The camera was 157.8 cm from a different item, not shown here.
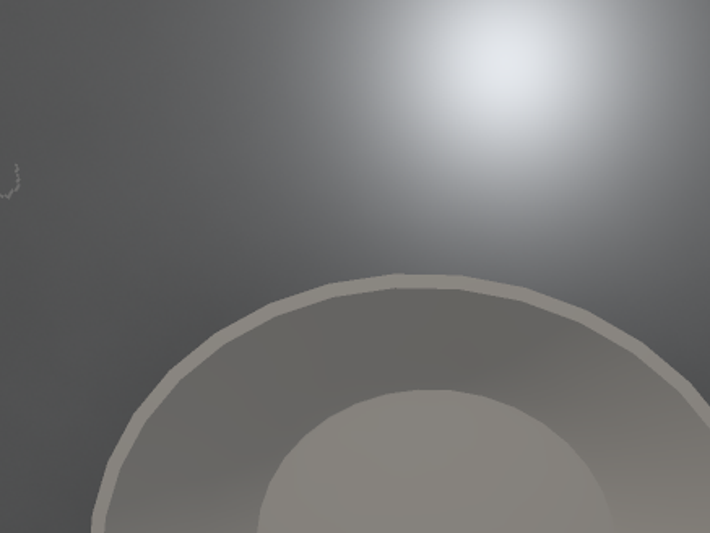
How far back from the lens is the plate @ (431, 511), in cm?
27.9 cm
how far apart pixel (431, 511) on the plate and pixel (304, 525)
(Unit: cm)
3.1 cm
